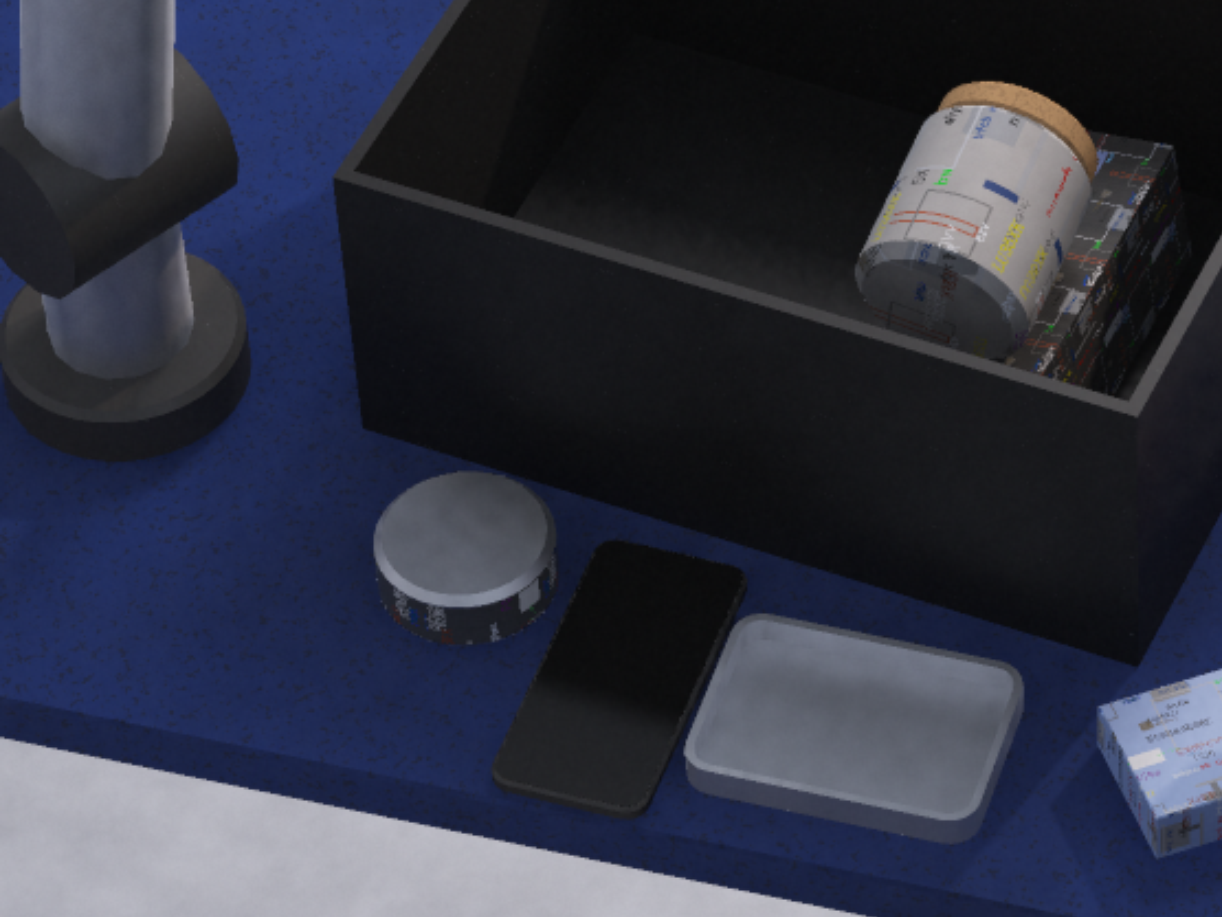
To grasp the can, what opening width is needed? 0.08 meters
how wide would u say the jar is 0.08 meters
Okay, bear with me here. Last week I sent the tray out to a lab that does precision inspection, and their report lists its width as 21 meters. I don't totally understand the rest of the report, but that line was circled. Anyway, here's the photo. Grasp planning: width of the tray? About 0.14 meters, going by the photo. Is 21 meters a typo?
